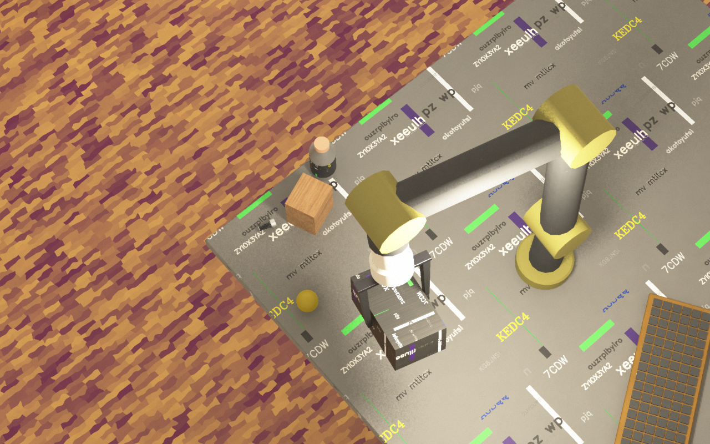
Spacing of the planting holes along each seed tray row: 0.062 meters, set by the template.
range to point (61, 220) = 3.6 meters
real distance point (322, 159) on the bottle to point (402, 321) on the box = 0.5 meters
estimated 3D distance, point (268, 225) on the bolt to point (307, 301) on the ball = 0.2 meters
